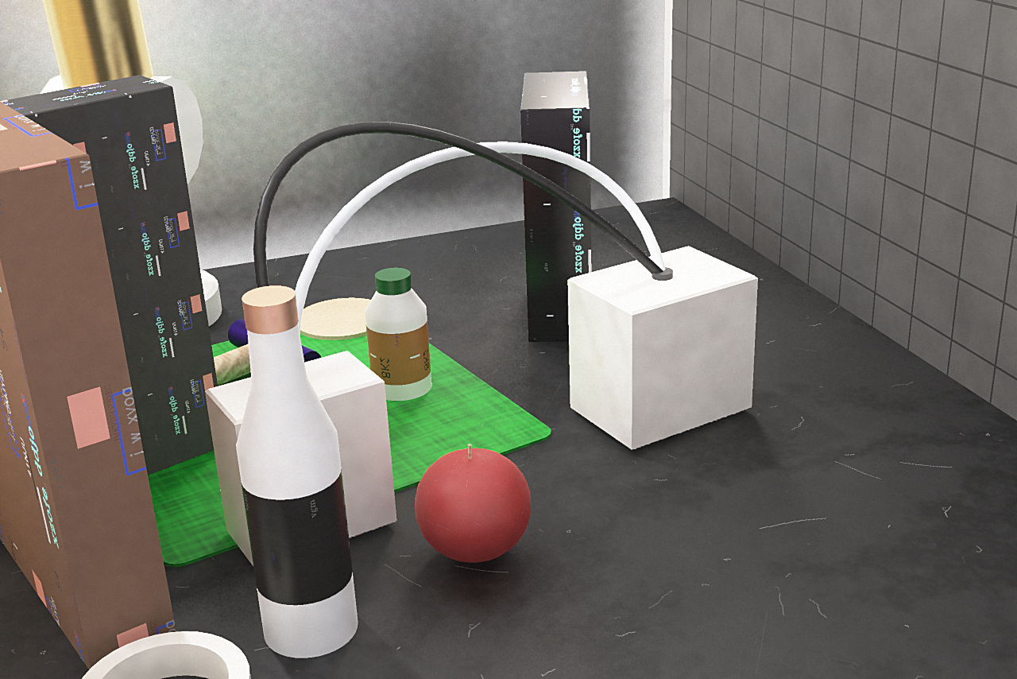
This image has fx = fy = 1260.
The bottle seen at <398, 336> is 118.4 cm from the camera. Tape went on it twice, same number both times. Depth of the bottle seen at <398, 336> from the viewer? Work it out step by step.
Distance ≈ 118.4 cm, as given
No estimate is needed, so the answer is 118.4 cm.
